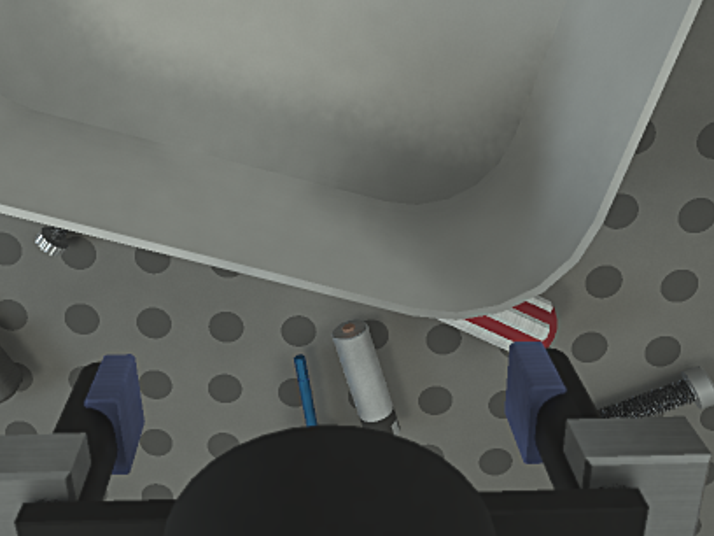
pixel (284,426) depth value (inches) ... 12.9
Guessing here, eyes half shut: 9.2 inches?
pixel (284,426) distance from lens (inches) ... 12.9
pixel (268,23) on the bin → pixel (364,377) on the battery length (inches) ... 5.4
